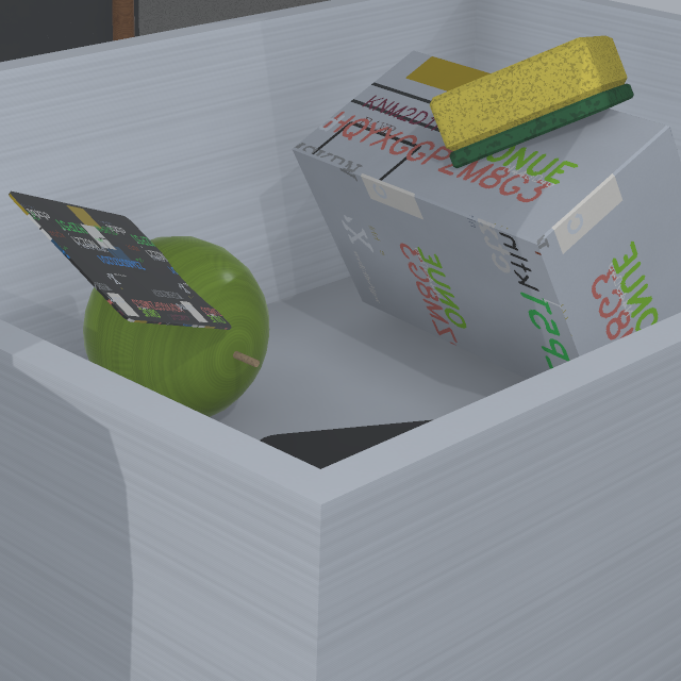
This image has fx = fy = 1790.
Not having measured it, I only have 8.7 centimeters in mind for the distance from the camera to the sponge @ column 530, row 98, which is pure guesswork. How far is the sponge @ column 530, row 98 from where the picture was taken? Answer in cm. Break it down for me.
Physical span ≈ 2.6 cm
Edge pixels: (517, 63), (545, 133)
Span in the image = √((545 - 517)² + (133 - 63)²) = 75 px
Distance from the camera = focal length · physical span / span in the image = 1790 · 2.6 / 75 = 62.1 cm
